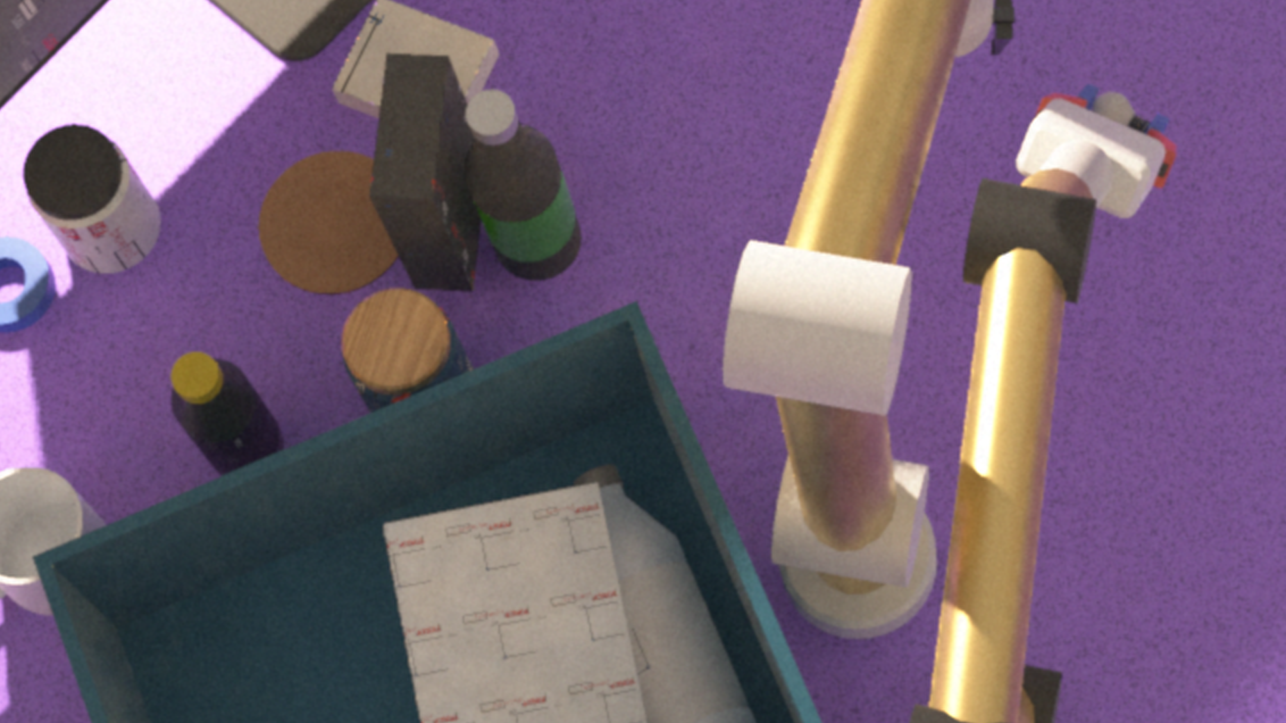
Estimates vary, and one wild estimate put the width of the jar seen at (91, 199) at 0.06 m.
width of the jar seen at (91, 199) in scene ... 0.07 m
